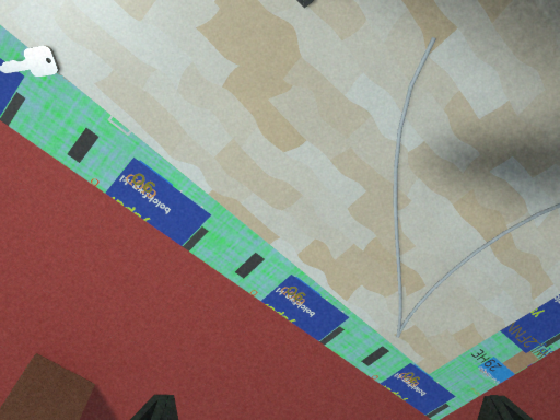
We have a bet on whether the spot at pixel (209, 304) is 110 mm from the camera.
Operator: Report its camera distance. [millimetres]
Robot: 1516 mm.
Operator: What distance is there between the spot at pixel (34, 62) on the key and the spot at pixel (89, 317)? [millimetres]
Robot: 1417 mm.
